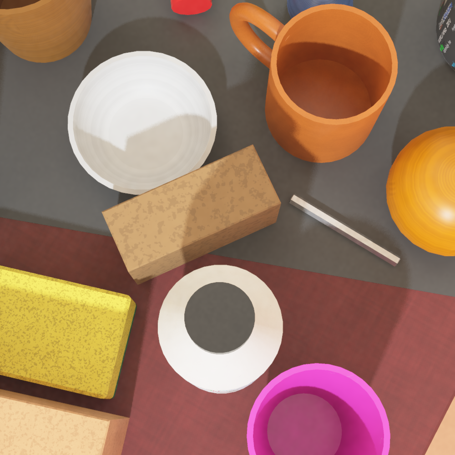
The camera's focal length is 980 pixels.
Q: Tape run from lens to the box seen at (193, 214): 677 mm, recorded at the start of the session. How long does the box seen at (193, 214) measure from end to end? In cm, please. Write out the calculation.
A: Depth ≈ 67.7 cm (as stated)
Edge pixels: (118, 248), (270, 181)
Span in the image = sqrt((270 - 118)^2 + (248 - 181)^2) = 166 px
True span = depth * span in the image / focal length = 67.7 * 166 / 980 = 11.5 cm
